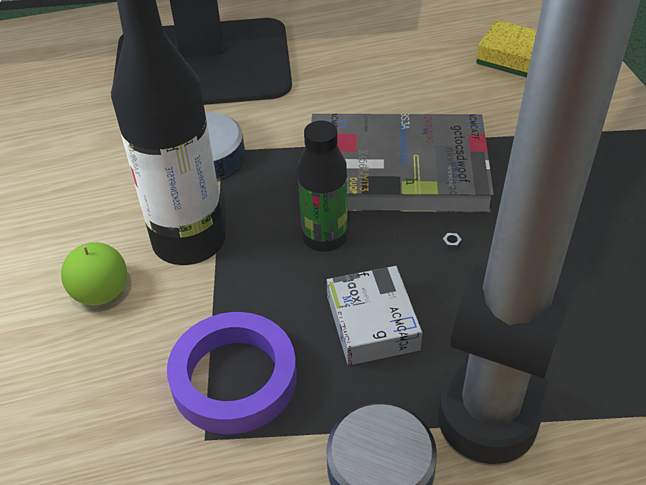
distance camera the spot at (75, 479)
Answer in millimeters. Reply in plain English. Around 648 millimeters.
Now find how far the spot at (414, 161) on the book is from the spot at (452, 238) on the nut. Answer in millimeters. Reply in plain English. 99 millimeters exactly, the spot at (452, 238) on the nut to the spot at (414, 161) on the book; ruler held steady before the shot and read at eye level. Based on your figure, 99 millimeters.
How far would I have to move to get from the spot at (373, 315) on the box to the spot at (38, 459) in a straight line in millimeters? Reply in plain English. Straight line: 305 millimeters.
